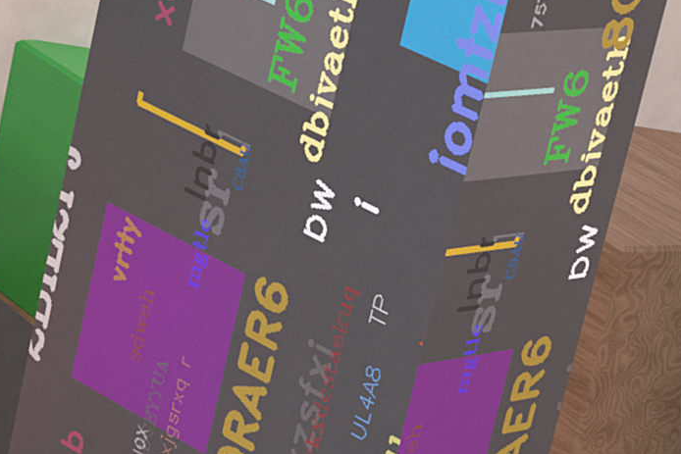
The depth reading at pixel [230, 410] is 52.9 centimeters.
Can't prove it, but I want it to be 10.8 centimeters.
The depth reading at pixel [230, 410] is 52.9 centimeters.
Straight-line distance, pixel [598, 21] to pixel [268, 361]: 7.7 centimeters.
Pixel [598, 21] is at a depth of 50.2 centimeters.
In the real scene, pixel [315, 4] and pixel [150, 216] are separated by 5.2 centimeters, point to point.
